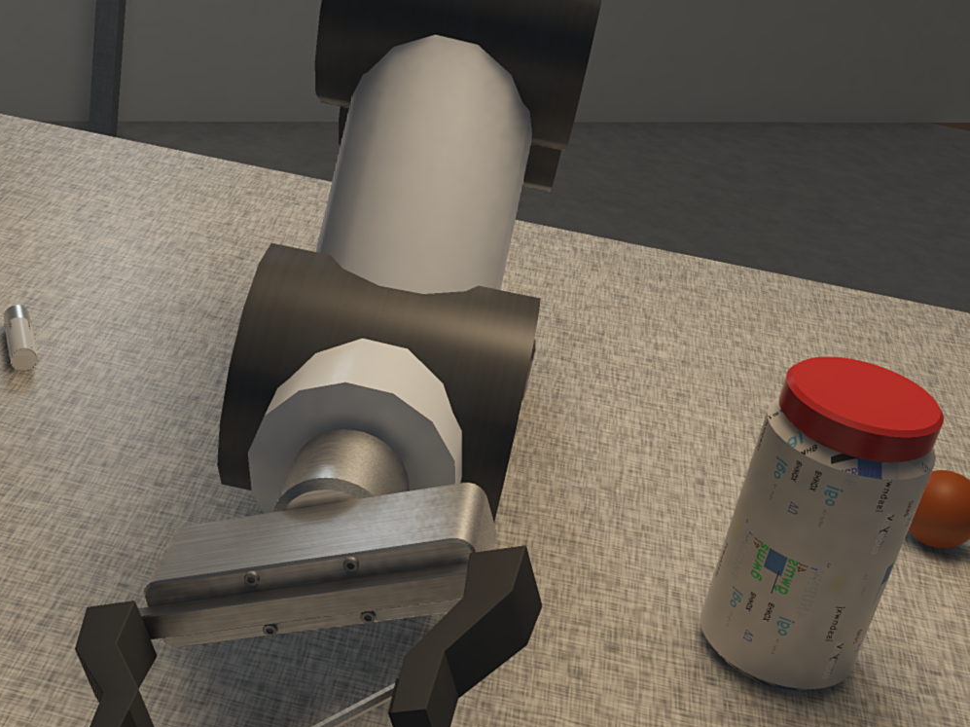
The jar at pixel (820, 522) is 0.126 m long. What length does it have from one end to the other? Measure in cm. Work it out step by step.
Actual size ≈ 12.6 cm, as given
There's nothing to calculate: the length is 12.6 cm.
